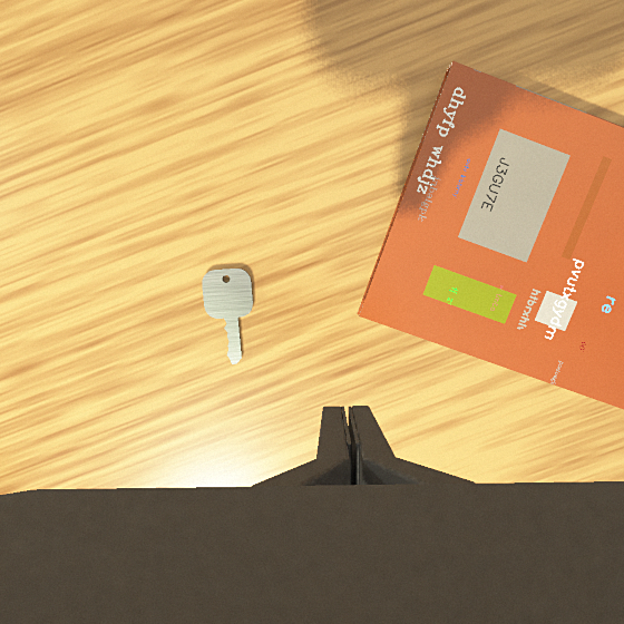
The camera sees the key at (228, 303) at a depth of 20.9 cm.
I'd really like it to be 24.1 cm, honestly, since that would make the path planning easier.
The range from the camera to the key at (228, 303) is 20.9 cm.
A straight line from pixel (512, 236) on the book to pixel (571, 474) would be 13.8 cm long.
